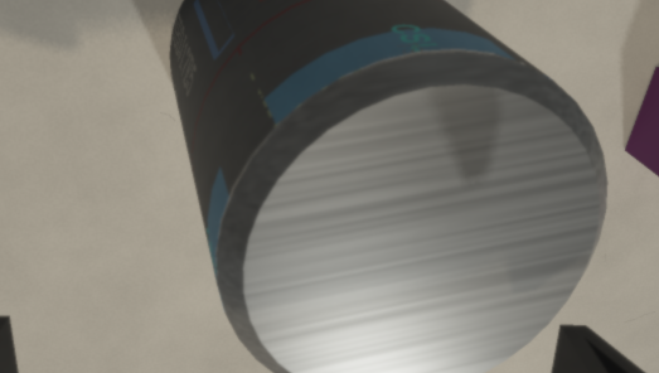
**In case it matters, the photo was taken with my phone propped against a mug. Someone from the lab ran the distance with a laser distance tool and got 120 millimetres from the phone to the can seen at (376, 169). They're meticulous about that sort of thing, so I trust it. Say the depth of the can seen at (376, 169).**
120 millimetres

